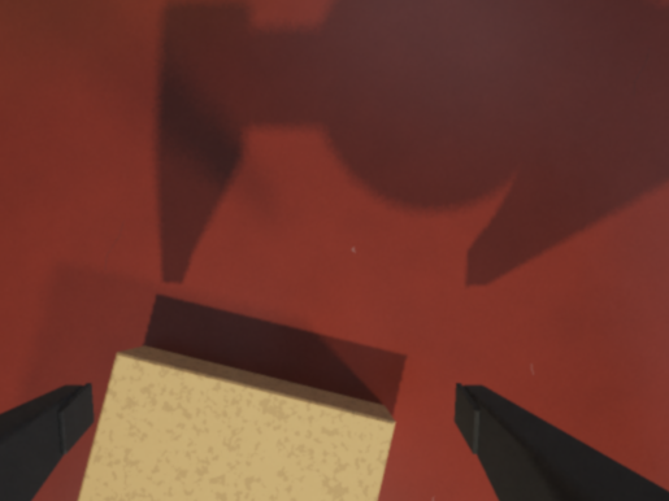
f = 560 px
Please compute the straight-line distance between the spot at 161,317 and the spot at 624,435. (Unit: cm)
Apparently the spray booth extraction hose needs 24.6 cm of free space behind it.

About 18.3 cm.

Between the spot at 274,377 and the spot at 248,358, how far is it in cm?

~1.2 cm

